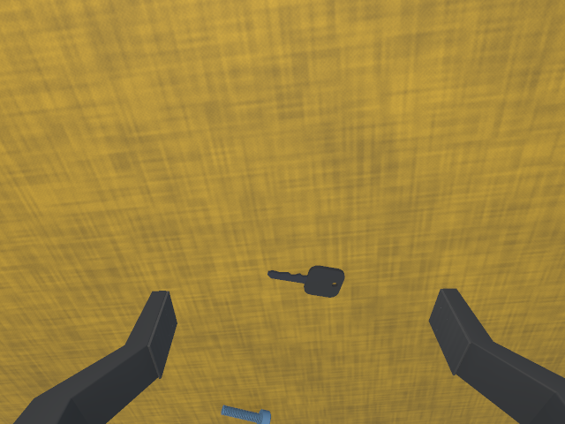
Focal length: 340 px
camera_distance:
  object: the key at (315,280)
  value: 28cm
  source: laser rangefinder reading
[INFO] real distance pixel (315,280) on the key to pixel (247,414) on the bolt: 20.2cm
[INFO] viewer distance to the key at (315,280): 28cm
